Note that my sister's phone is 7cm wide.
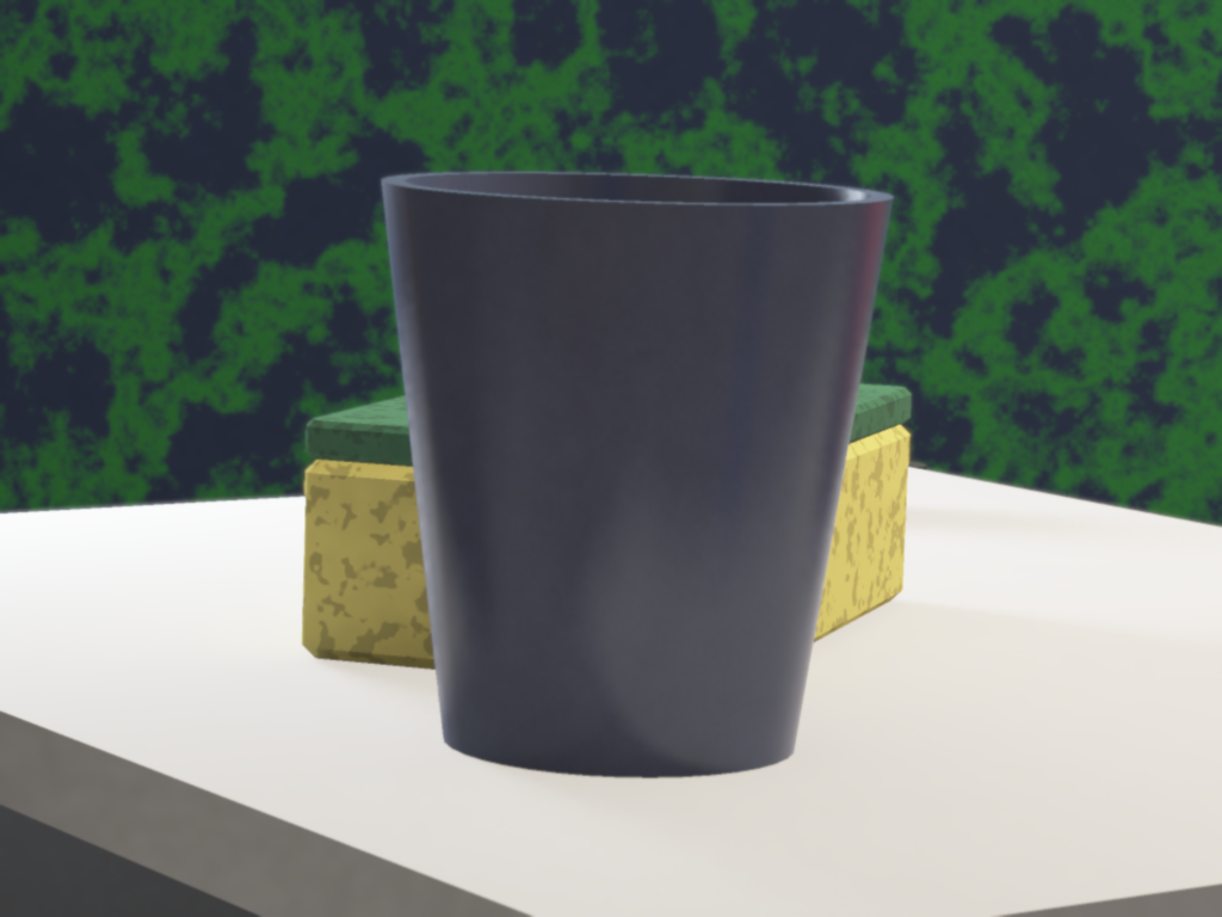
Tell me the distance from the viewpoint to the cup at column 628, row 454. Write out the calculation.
Physical size ≈ 5.8 cm
Opposite edges: (413, 468), (841, 483)
Size in the image = √((841 - 413)² + (483 - 468)²) = 428 px
Focal length ≈ 3950 px
Distance = focal length · physical size / size in the image = 3950 · 5.8 / 428 = 53.5 cm
